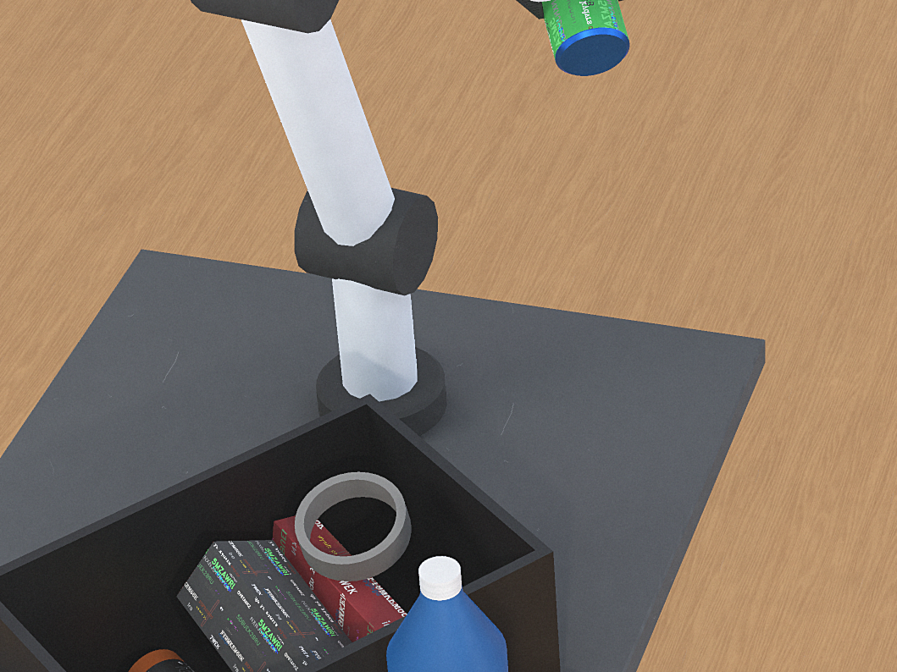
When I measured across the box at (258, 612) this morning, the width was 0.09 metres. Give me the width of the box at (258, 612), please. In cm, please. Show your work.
True span = 9.0 cm (your figure)
So the width is 9.0 cm.
